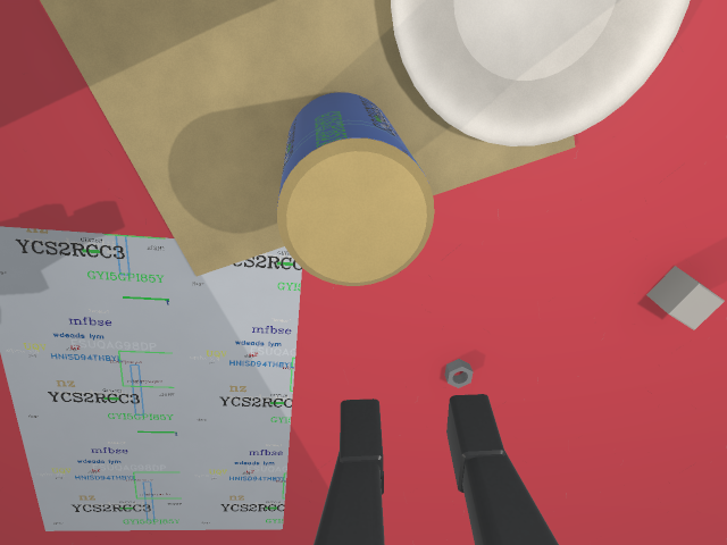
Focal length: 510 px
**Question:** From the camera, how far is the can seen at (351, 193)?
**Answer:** 20.4 cm.

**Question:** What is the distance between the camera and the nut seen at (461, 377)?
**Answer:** 41.2 cm.

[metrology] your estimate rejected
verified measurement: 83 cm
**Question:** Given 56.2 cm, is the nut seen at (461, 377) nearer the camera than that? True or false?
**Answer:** False.

